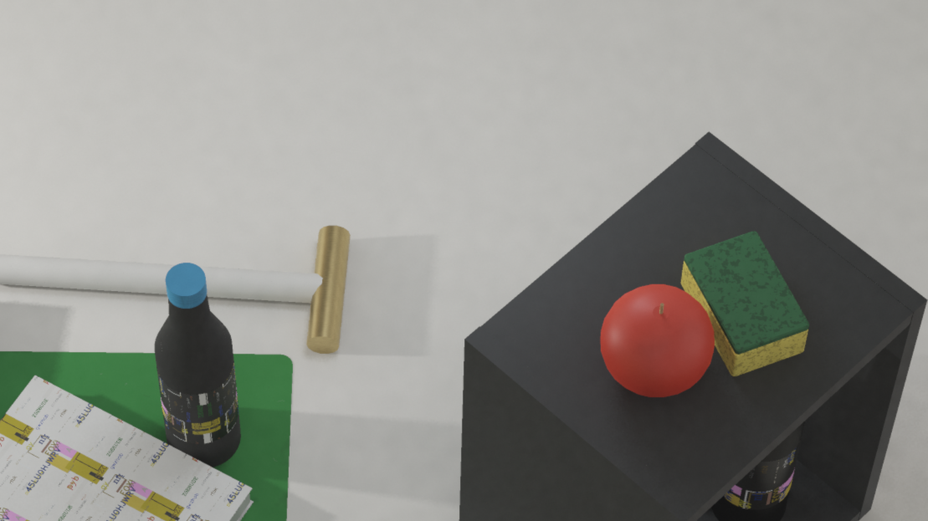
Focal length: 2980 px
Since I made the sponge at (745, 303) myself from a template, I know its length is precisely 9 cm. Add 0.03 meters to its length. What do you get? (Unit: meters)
0.12 meters

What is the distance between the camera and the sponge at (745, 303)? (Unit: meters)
approx. 1.99 meters

